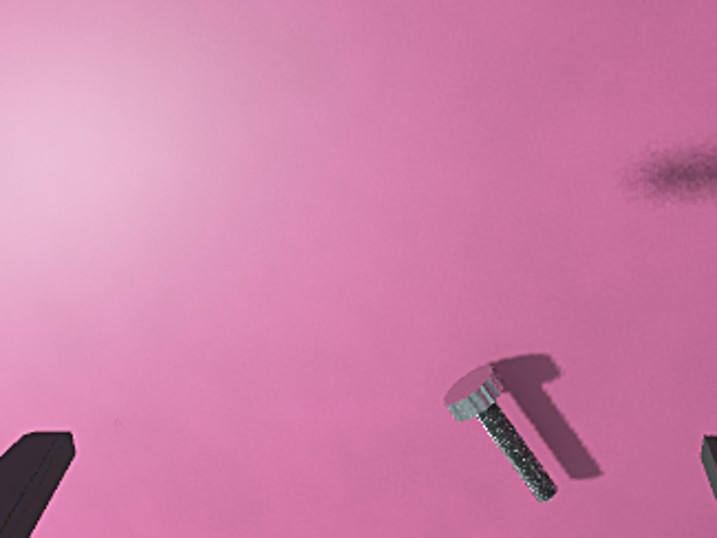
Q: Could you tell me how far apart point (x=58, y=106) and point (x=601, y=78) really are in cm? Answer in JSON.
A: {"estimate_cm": 13.6}
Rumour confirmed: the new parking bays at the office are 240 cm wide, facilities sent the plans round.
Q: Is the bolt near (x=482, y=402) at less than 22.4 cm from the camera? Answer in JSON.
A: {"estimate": true}
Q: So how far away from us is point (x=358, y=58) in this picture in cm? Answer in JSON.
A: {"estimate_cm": 18.4}
